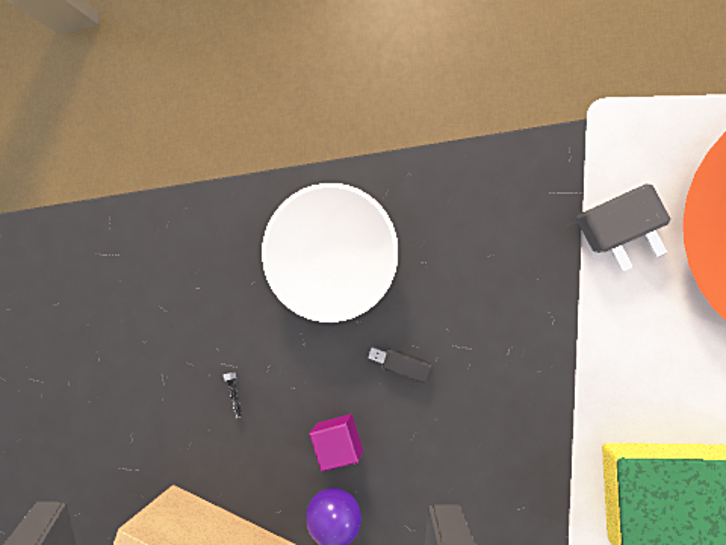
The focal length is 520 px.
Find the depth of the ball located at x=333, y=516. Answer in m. 0.358 metres
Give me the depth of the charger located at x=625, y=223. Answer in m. 0.345 metres
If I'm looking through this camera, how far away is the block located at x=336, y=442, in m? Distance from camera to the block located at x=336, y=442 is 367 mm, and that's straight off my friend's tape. 0.367 metres
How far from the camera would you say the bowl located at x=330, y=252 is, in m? 0.392 metres
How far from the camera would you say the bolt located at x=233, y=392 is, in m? 0.4 metres
